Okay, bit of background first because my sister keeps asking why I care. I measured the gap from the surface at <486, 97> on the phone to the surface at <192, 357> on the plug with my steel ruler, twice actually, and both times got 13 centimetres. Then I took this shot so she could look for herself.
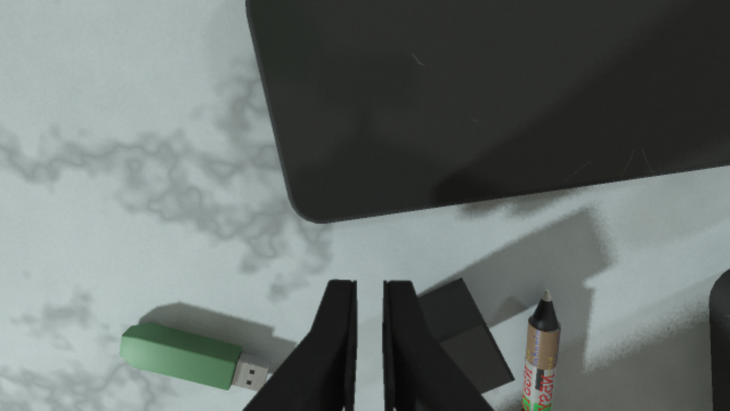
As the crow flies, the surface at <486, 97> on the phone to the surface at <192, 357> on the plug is 13 centimetres.
